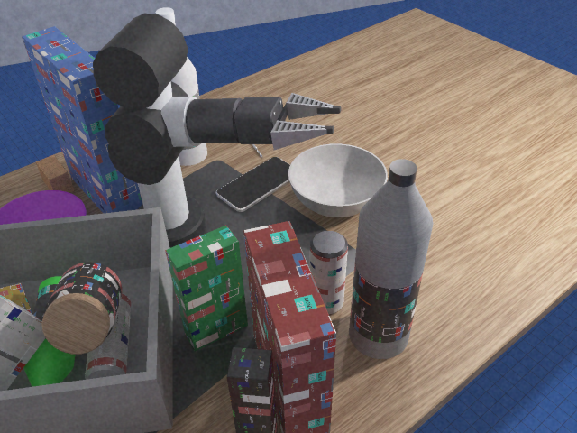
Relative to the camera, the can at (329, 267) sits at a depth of 802 mm.
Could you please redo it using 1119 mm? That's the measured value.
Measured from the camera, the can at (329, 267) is 1119 mm away.
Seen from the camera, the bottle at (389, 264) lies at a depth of 958 mm.
